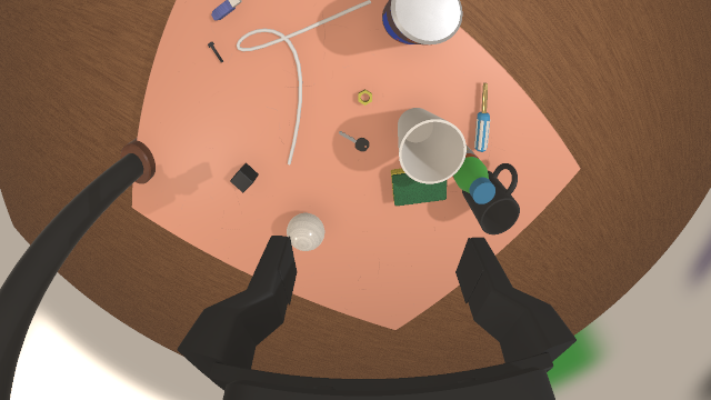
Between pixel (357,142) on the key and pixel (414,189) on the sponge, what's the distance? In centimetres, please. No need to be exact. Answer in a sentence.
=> It's about 12 centimeters.
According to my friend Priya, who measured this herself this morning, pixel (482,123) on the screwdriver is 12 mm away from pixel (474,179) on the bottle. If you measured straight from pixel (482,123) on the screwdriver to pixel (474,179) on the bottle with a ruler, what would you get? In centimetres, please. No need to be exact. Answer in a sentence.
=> I think there's been a mix-up: it looks like 12 centimeters, not 12 mm.
